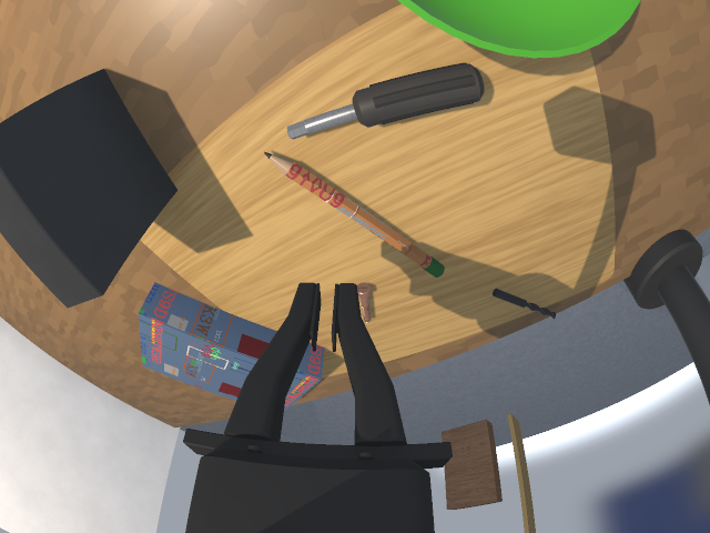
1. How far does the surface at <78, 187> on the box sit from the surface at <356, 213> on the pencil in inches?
6.1 inches.
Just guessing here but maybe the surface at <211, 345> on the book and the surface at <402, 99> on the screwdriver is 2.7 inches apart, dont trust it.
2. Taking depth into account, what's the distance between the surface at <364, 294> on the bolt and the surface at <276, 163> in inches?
4.5 inches.
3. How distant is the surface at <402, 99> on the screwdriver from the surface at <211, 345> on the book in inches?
9.3 inches.
